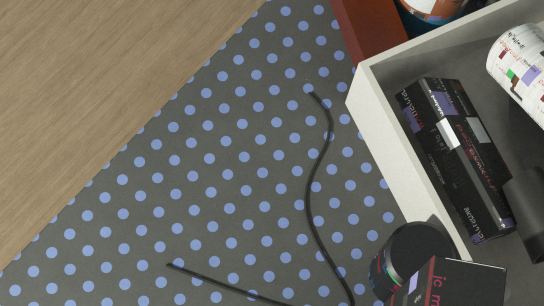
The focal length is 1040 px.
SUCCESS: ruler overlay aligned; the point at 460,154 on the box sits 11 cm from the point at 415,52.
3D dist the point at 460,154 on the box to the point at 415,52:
11 cm
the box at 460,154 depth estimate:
98.2 cm
